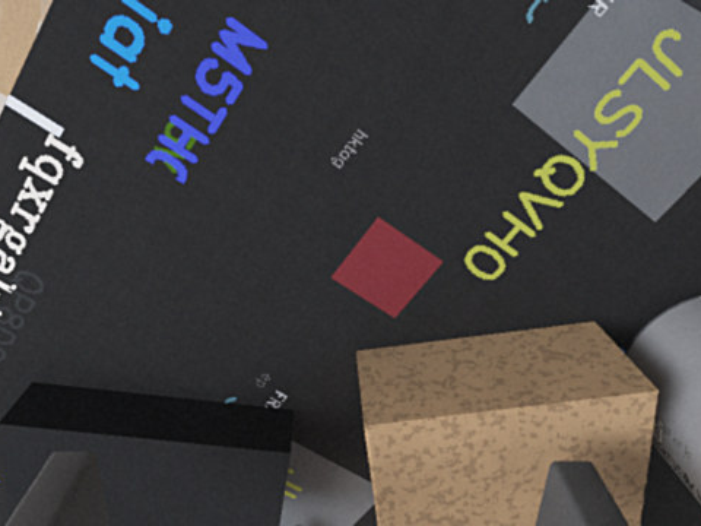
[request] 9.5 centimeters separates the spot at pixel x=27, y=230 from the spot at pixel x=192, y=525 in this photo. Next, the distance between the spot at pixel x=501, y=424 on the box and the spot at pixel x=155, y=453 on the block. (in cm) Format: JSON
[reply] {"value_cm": 9.1}
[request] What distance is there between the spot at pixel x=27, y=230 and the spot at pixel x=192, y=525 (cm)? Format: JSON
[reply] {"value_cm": 9.5}
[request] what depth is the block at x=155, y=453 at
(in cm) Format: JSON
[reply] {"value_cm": 14.4}
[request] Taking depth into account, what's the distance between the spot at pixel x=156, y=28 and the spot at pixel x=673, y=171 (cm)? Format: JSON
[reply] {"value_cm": 13}
